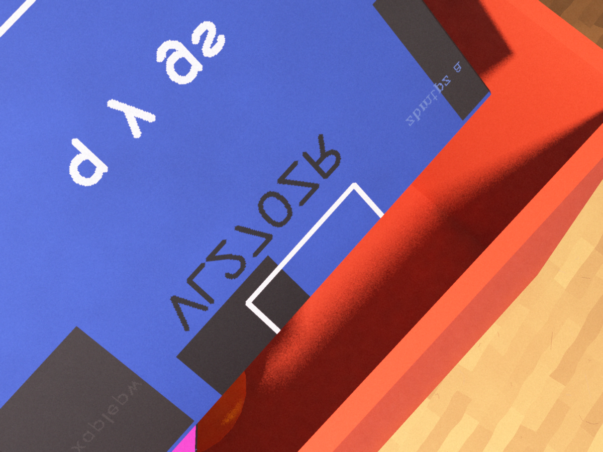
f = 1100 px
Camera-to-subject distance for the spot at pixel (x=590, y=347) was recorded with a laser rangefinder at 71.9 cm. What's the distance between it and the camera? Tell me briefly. 71.9 cm, going by the figure you gave.
